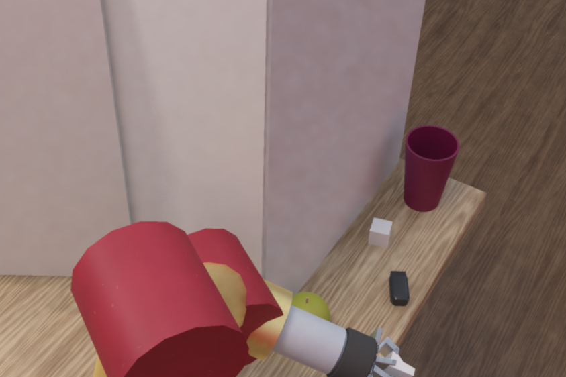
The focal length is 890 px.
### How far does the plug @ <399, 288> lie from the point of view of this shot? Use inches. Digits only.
47.1

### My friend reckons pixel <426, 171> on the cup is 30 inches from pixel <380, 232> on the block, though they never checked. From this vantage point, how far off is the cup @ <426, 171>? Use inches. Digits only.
49.6

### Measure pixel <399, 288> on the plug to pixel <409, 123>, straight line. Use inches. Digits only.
69.4

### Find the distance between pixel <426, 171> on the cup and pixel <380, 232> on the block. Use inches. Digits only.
4.2

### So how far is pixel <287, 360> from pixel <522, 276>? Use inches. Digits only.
58.2

